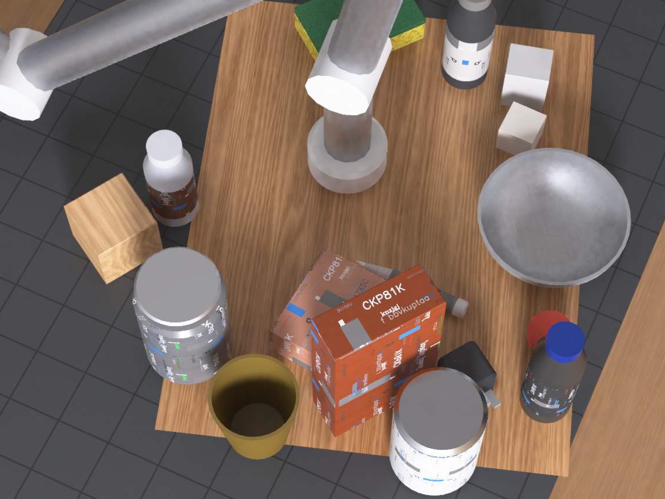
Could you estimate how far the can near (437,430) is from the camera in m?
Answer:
Estimated at 1.26m.
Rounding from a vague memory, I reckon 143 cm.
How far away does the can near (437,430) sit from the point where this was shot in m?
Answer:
Maybe 1.26m.
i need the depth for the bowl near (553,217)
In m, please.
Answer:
The bowl near (553,217) sits about 1.46m away.
